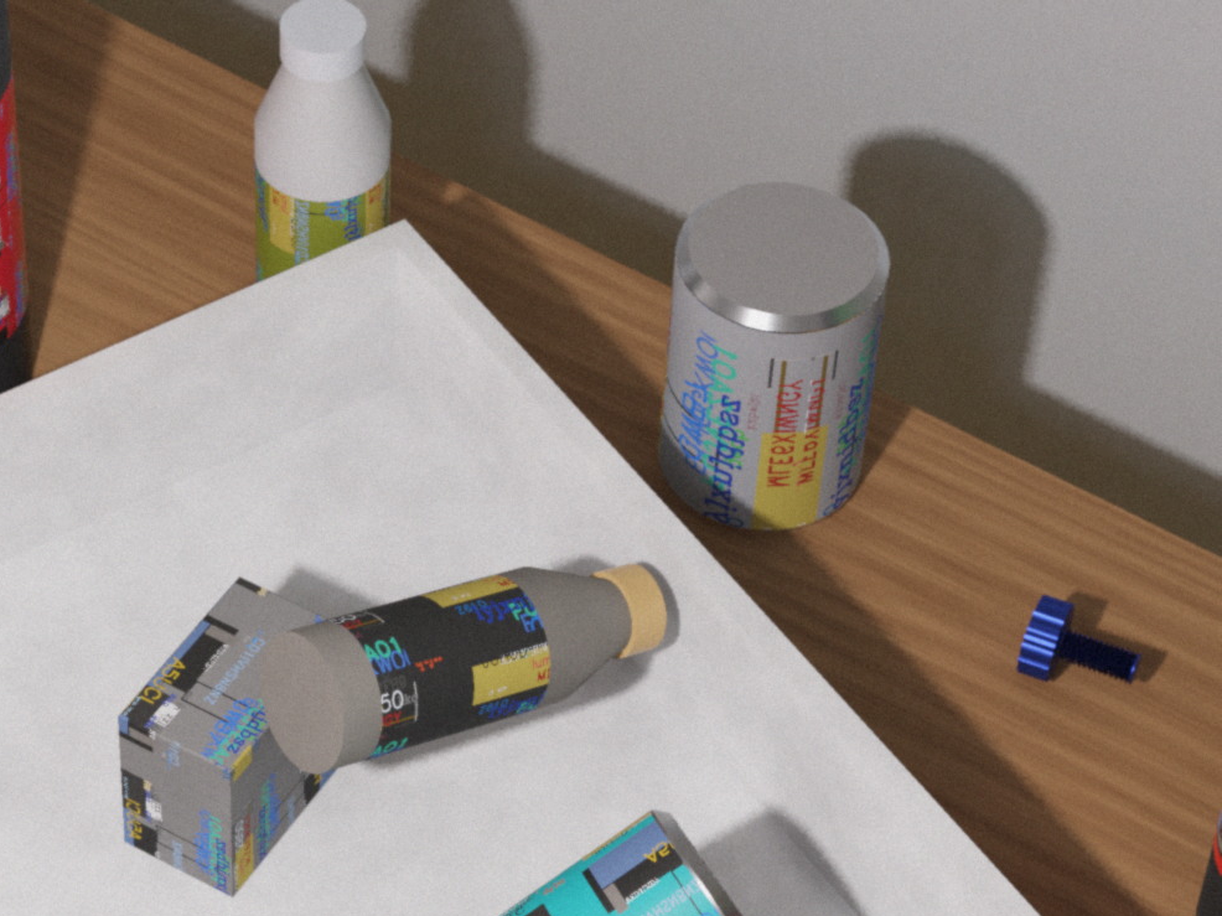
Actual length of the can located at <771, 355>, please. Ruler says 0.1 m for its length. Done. 0.1 m
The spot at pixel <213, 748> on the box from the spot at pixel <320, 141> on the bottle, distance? about 0.19 m
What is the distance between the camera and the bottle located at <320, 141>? about 1.17 m
